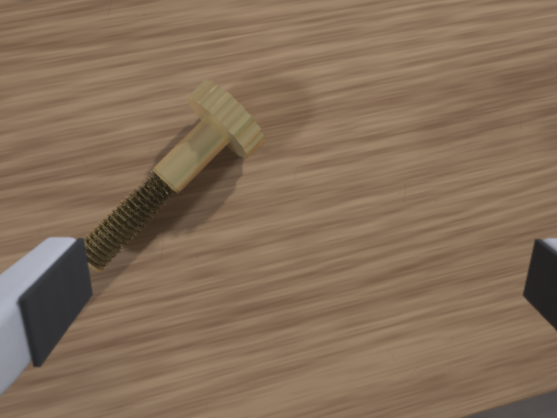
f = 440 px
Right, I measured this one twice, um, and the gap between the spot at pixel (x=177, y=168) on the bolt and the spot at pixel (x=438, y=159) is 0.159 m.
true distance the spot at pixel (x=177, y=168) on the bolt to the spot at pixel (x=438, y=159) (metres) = 0.159
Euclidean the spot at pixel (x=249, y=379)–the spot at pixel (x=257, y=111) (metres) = 0.156
